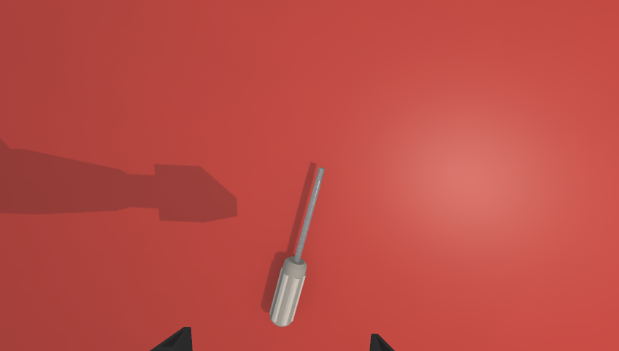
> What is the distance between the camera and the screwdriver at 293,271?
Roughly 24.8cm.
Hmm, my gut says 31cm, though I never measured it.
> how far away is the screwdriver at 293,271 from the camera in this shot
Roughly 24.8cm.
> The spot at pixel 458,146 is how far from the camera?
Roughly 24.4cm.
